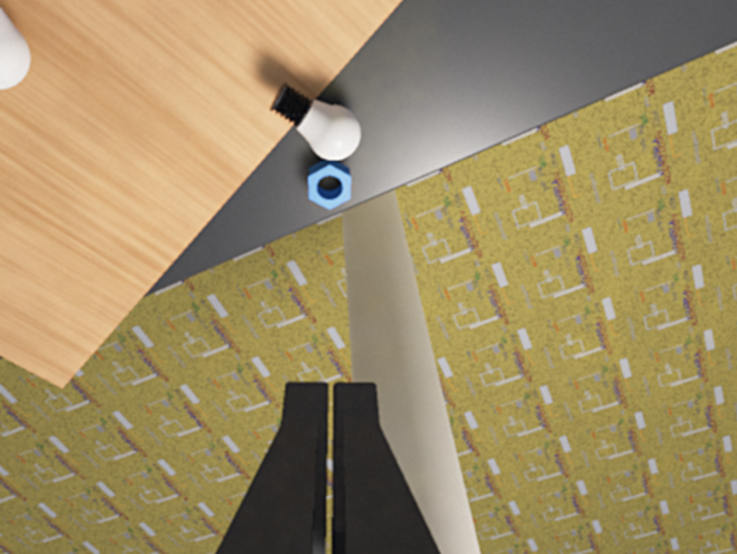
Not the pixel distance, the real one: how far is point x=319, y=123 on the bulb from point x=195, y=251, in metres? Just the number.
0.1

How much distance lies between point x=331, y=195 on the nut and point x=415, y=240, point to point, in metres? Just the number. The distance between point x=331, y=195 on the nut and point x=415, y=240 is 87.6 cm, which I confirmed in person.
0.876

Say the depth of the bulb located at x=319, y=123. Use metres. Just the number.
0.263

